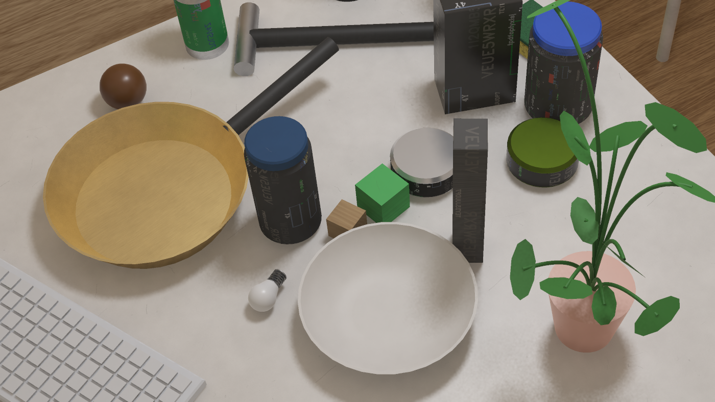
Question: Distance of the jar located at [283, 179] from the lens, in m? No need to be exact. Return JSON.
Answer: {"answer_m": 1.2}

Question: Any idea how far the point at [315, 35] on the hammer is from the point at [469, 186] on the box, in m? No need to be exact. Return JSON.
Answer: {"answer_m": 0.41}

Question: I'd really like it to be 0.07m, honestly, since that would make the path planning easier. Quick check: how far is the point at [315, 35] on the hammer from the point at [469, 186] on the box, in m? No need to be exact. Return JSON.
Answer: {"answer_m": 0.41}

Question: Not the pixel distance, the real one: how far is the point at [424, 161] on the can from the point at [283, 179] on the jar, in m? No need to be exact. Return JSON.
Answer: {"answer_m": 0.2}

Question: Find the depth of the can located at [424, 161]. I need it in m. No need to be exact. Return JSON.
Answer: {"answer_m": 1.32}

